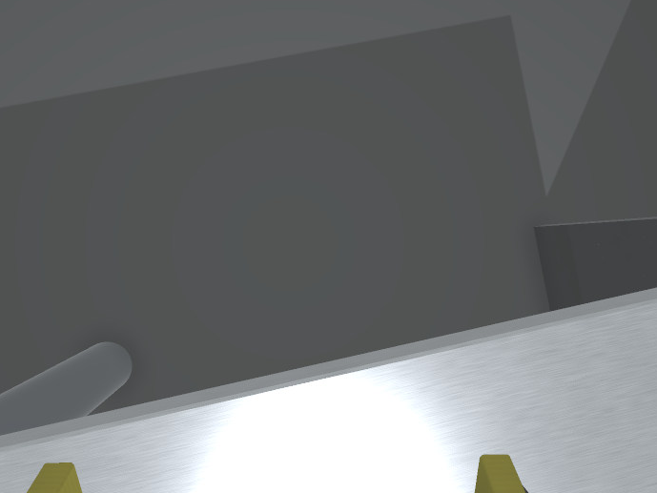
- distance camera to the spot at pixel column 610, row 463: 30 cm
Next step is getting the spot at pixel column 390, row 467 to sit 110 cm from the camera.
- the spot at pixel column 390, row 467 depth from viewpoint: 29 cm
